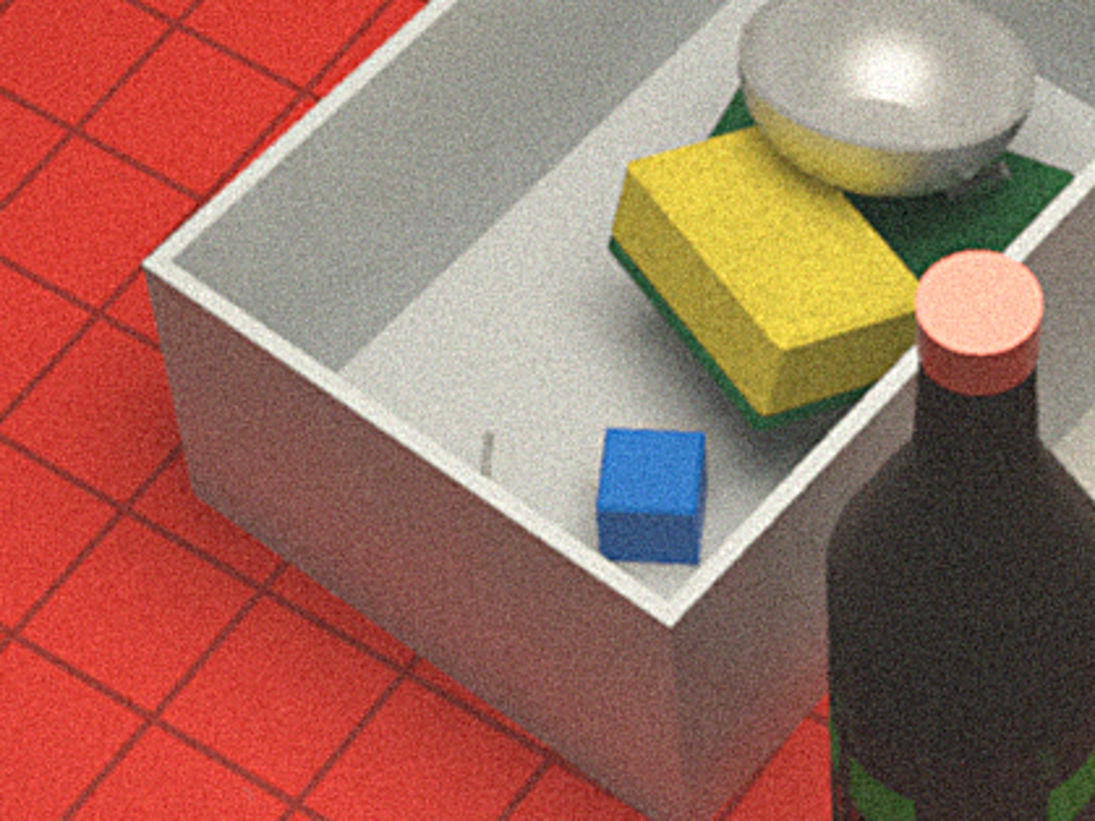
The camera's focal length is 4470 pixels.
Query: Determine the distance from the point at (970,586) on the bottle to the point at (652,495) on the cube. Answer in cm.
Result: ~25.2 cm.
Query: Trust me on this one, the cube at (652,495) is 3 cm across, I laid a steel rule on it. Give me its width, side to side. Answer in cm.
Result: 3 cm.
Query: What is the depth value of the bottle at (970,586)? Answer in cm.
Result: ~105.6 cm.
